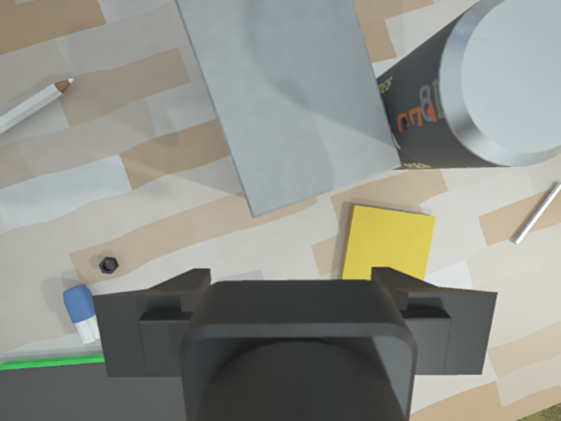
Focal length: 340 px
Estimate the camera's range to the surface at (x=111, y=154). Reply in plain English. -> It's roughly 22 cm from the lens.
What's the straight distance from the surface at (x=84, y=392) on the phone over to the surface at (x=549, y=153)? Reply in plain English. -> Looks like 27.8 cm.
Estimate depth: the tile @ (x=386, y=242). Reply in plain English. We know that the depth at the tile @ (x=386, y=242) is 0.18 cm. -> That 0.18 cm doesn't fit this picture. I'd estimate 23.6 cm.
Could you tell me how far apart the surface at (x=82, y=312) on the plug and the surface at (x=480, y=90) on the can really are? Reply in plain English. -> approx 23.6 cm
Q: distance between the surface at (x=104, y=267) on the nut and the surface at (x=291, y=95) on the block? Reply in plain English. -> Somewhere around 17.1 cm.
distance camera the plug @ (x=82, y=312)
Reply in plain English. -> 21.5 cm.
